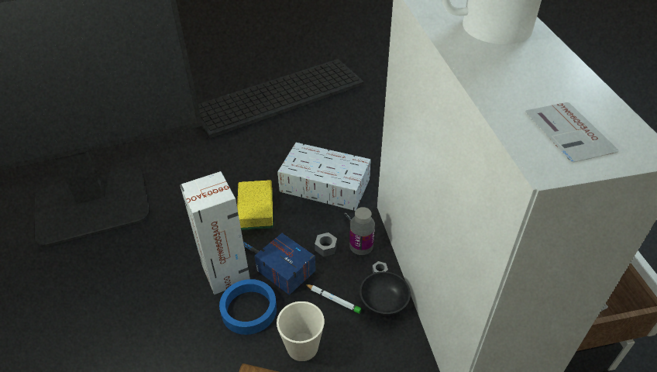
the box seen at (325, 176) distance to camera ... 111 cm
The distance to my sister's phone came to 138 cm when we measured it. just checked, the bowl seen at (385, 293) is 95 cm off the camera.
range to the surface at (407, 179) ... 86 cm
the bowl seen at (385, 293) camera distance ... 95 cm
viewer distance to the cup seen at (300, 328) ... 89 cm
